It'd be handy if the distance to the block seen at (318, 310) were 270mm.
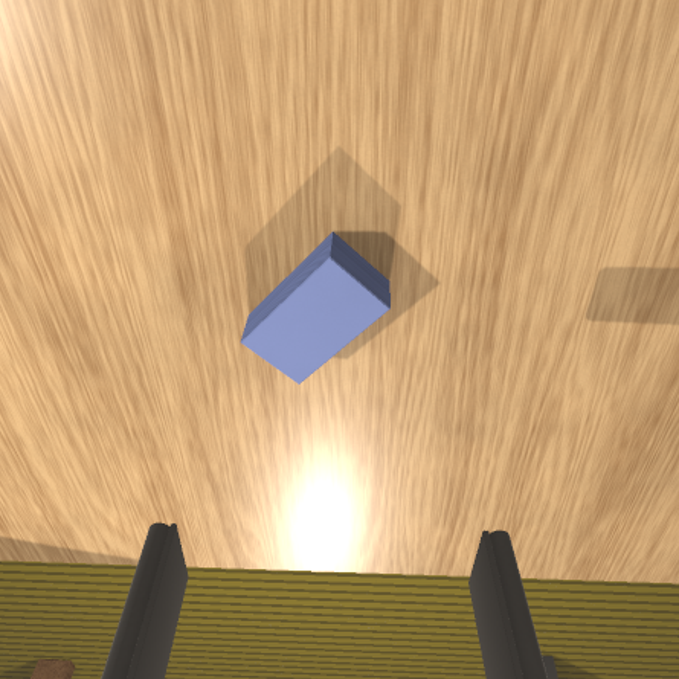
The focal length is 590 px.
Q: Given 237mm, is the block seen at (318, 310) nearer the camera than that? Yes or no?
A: yes
